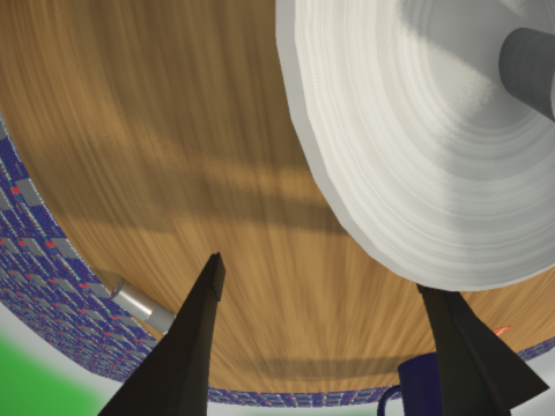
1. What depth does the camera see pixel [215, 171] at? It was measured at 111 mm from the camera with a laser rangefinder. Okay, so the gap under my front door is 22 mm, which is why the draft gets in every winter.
That's 111 mm.
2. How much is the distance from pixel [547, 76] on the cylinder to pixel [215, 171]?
Straight line: 126 mm.
